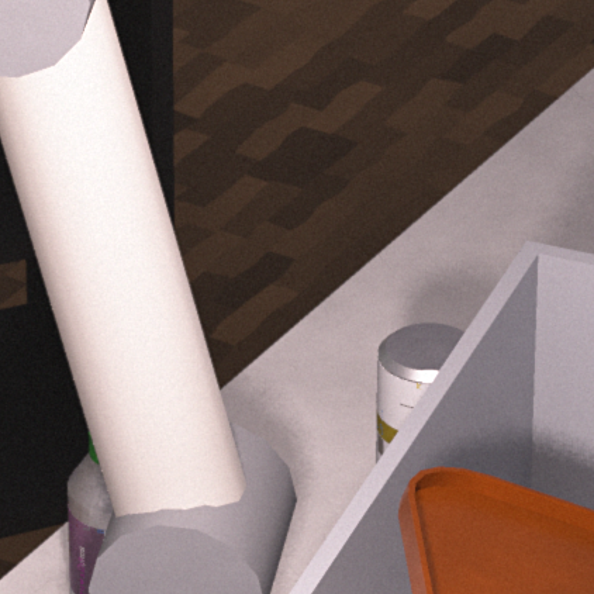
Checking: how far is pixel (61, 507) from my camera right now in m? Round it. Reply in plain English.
Around 4.2 m.

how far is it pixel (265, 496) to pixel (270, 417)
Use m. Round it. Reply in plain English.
It's about 0.3 m.

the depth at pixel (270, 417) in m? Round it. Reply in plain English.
It's roughly 3.3 m from the lens.

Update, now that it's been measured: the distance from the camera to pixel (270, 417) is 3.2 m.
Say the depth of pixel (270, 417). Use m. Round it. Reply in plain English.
It's 3.2 m away.

